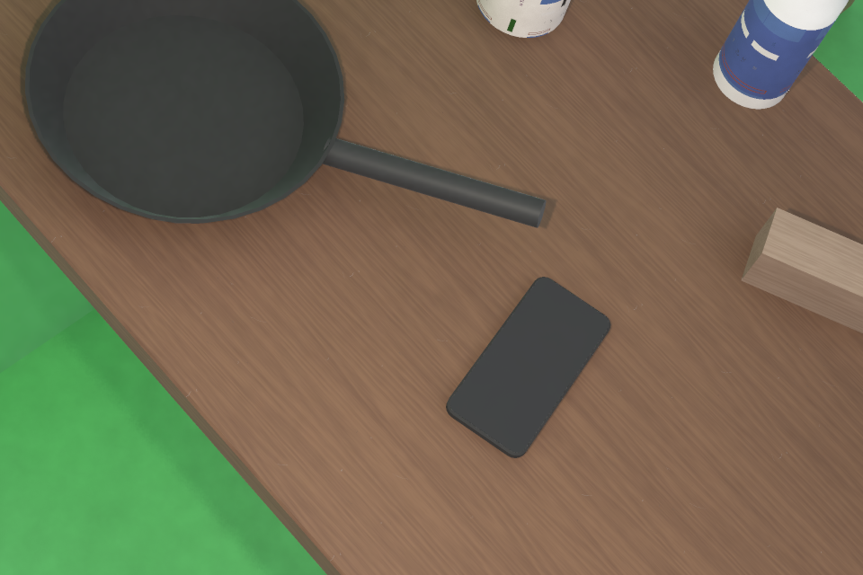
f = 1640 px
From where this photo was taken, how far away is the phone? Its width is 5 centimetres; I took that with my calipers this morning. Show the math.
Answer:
Actual size ≈ 5.0 cm (given)
Opposite edges: (490, 340), (566, 392)
Size in pixels = √((566 − 490)² + (392 − 340)²) = 92 px
Distance = focal length × actual size ÷ size in pixels = 1640 × 5.0 ÷ 92 = 89.1 cm
